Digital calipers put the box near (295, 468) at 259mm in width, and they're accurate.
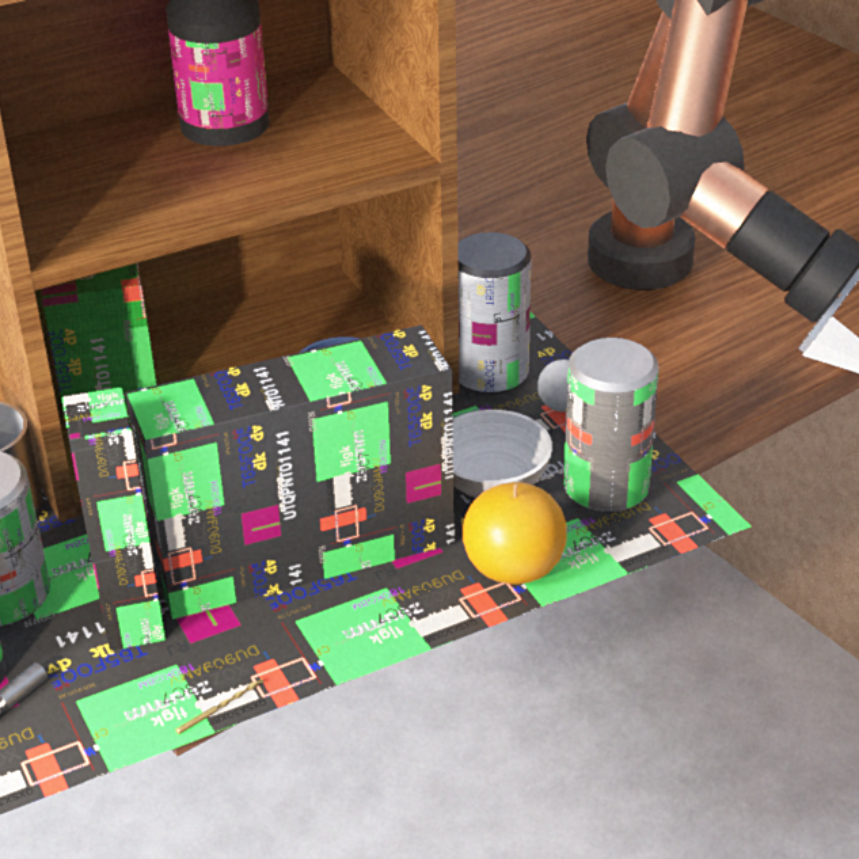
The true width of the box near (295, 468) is 259mm.
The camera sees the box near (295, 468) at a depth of 1379mm.
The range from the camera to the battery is 1343mm.
